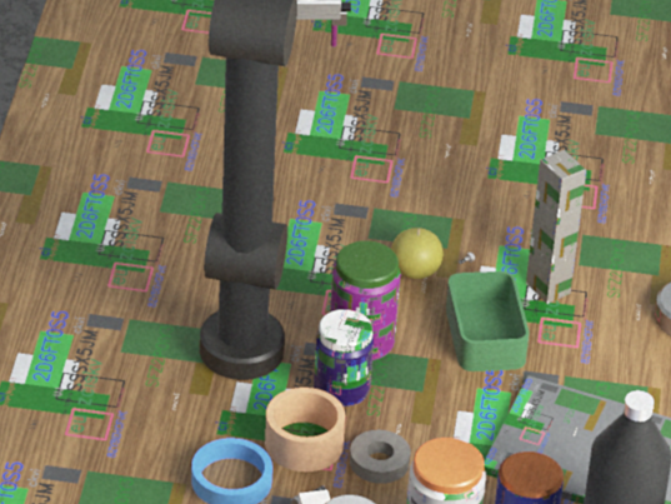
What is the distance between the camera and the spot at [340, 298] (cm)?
399 cm
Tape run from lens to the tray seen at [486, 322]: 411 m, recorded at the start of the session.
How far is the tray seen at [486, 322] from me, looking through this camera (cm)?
It looks closer to 411 cm, so I'd double-check that 411 m.
